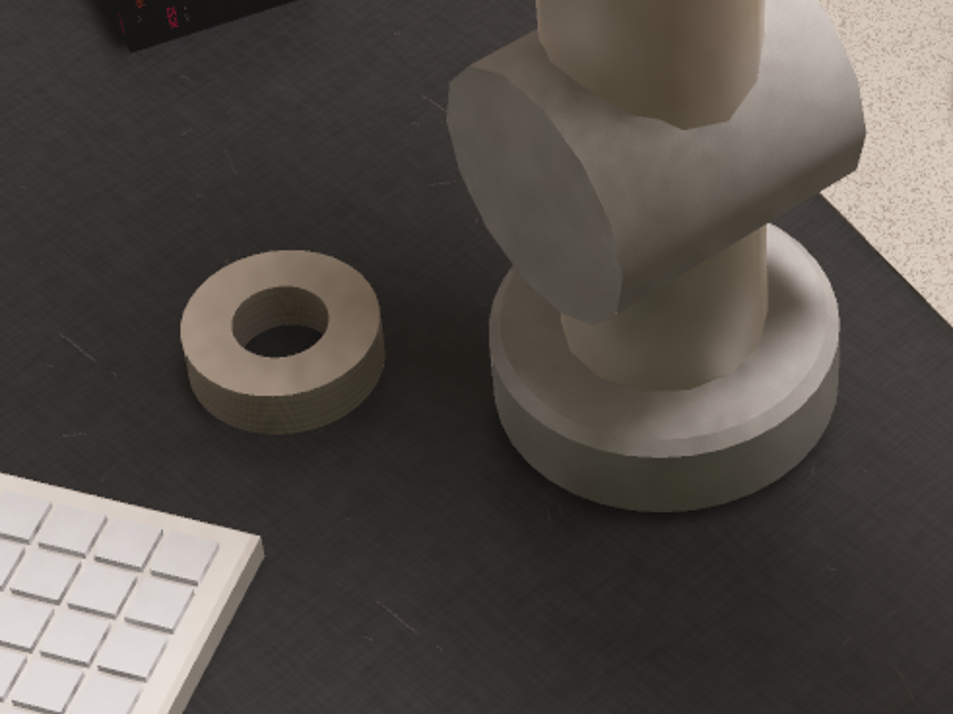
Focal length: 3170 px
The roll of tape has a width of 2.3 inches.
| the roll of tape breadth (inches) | 2.3 |
